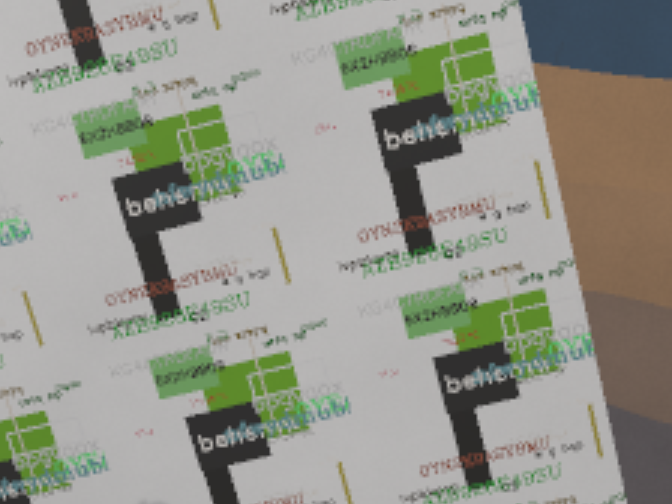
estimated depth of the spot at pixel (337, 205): 0.225 m
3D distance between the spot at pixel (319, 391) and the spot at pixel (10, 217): 0.073 m
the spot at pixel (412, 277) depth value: 0.23 m
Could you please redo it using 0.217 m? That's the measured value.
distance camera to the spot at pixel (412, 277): 0.217 m
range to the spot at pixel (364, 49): 0.204 m
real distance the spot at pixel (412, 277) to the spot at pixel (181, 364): 0.048 m
